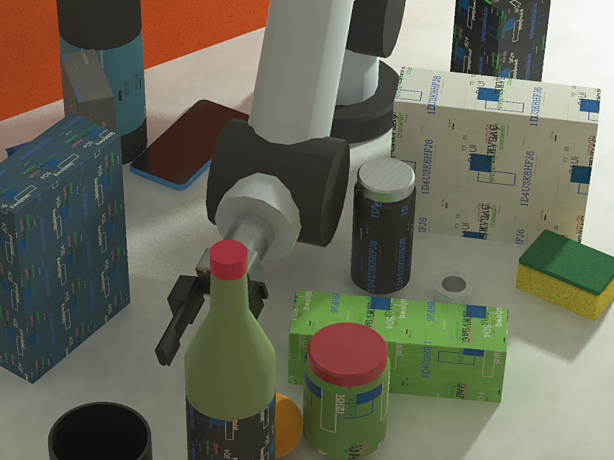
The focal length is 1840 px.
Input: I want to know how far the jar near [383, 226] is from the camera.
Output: roughly 1.81 m
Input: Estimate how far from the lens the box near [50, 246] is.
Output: roughly 1.7 m
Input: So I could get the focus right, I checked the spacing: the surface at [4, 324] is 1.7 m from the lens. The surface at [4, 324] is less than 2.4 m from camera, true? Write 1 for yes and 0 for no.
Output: 1
